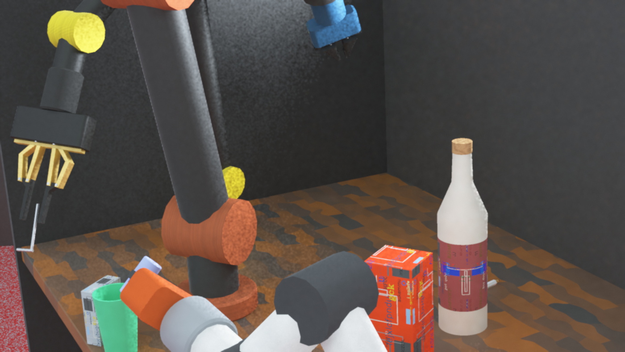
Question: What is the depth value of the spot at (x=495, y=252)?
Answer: approx. 1.95 meters

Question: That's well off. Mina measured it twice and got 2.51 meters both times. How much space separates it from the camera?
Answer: 2.51 meters

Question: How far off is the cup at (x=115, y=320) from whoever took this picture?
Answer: approx. 2.03 meters

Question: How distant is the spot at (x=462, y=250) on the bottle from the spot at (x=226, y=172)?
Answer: approx. 0.75 meters

